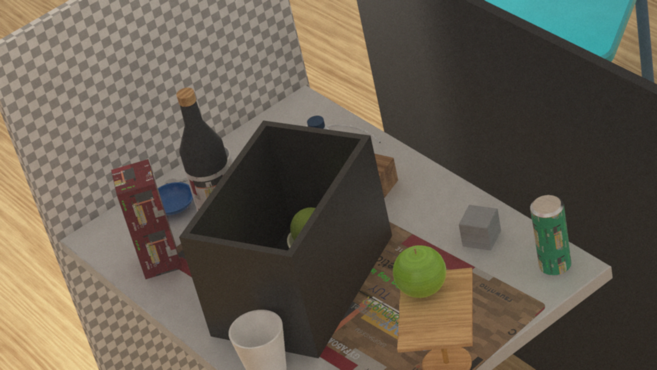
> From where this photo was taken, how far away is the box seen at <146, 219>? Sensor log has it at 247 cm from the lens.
You said it's 247 cm.
